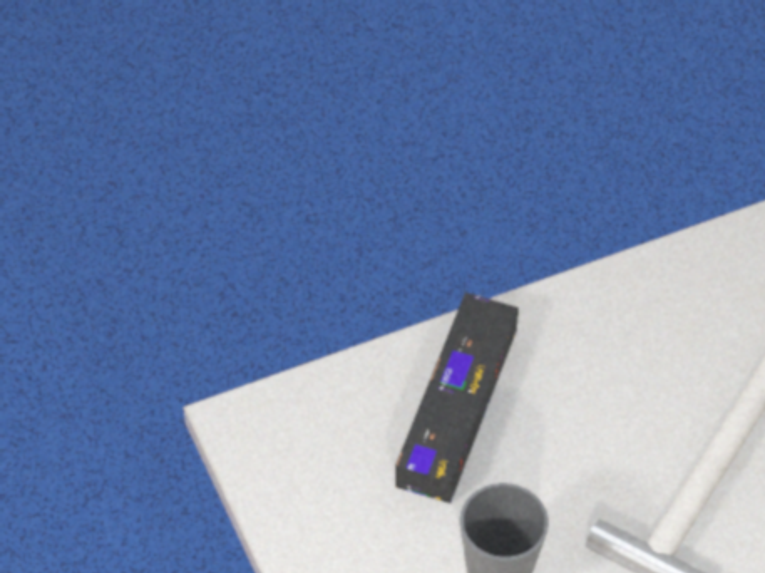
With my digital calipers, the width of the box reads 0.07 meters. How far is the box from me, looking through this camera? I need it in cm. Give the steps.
Real size = 7.0 cm (given)
Edge pixels: (427, 386), (486, 409)
Size in pixels = √((486 - 427)² + (409 - 386)²) = 63 px
Focal length ≈ 2290 px
Depth = focal length · real size / size in pixels = 2290 · 7.0 / 63 = 254.4 cm
